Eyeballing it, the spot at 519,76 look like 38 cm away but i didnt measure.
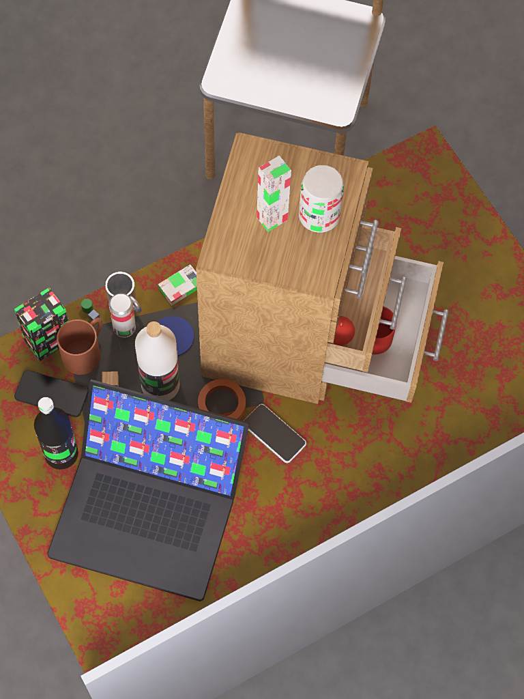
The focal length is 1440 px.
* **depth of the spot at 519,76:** 452 cm
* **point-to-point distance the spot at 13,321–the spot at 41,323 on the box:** 101 cm
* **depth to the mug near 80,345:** 332 cm
